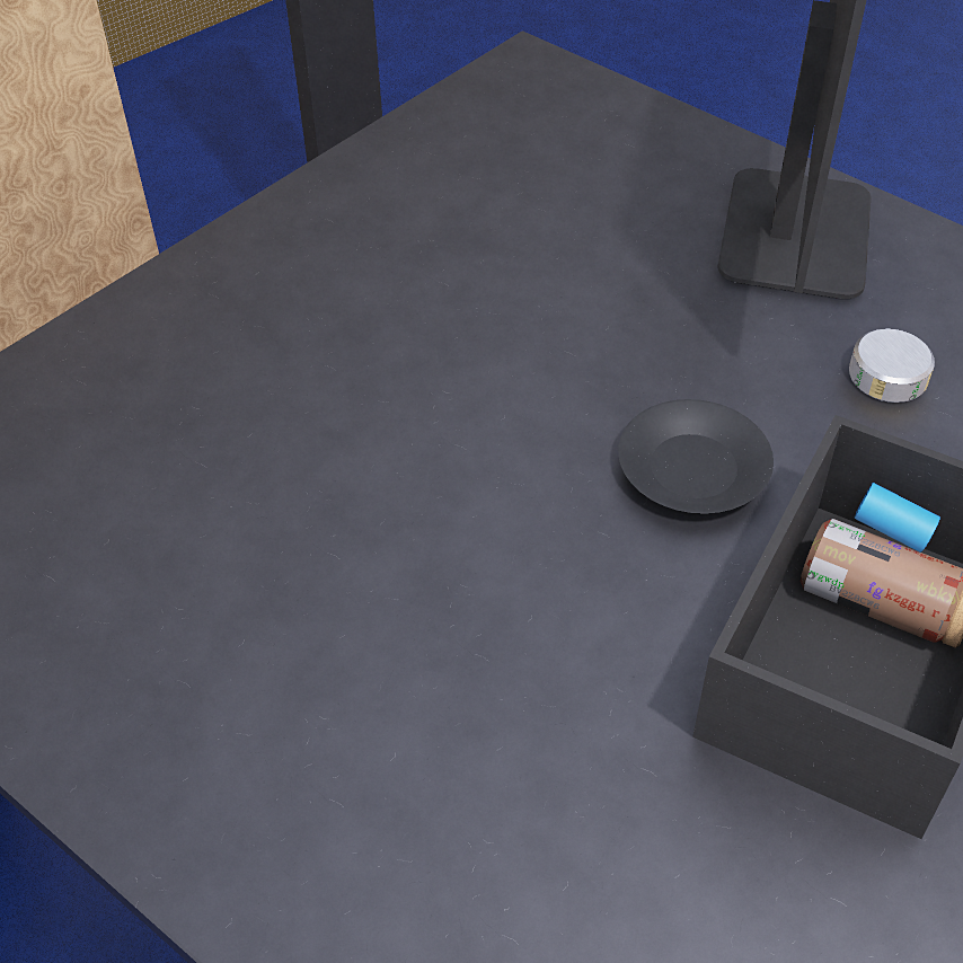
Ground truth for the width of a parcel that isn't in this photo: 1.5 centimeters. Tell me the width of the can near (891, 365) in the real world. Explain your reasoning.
Depth ≈ 137.0 cm
Edge pixels: (852, 352), (929, 378)
Apparent size = √((929 − 852)² + (378 − 352)²) = 81 px
Focal length ≈ 1310 px
Real size = depth × apparent size ÷ focal length = 137.0 × 81 ÷ 1310 = 8.5 cm
